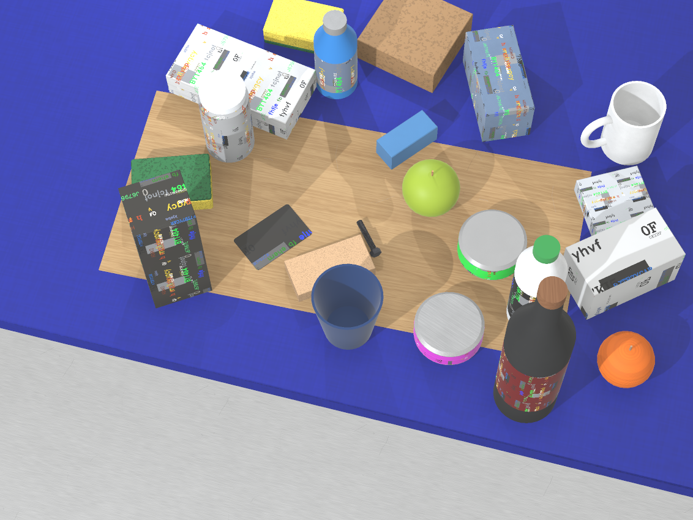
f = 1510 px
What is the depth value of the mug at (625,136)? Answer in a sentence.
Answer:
The z-distance from the camera to the mug at (625,136) is 6.2 ft.
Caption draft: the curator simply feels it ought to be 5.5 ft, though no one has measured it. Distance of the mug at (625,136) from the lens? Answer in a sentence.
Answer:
The mug at (625,136) is at a depth of 6.2 ft.
